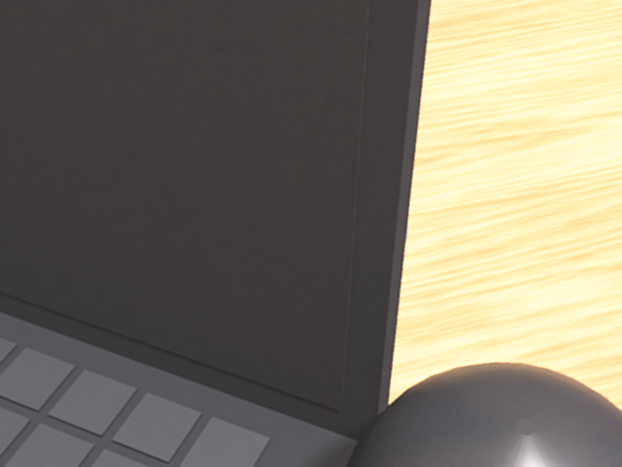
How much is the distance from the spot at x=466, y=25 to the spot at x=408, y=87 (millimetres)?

246

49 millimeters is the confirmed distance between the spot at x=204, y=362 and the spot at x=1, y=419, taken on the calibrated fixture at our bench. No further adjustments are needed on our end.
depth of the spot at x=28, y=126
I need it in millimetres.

207

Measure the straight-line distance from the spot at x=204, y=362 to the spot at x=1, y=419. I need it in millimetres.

49

